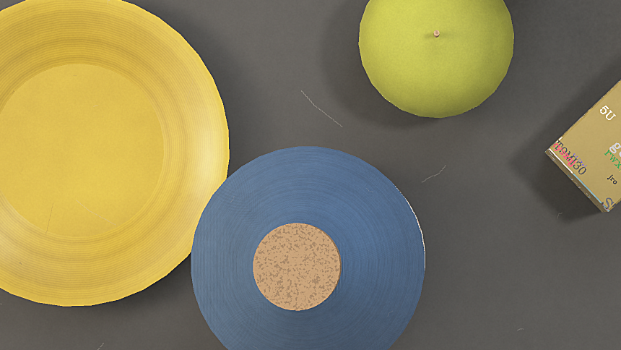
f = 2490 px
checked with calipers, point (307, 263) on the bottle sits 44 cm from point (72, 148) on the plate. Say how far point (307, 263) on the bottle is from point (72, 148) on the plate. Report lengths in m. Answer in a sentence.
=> Going straight from point (307, 263) on the bottle to point (72, 148) on the plate covers 0.44 meters.
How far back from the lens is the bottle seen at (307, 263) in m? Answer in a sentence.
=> The camera depth at the bottle seen at (307, 263) is 1.122 meters.
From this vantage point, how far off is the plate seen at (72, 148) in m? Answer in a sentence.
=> The camera sees the plate seen at (72, 148) at a depth of 1.533 meters.
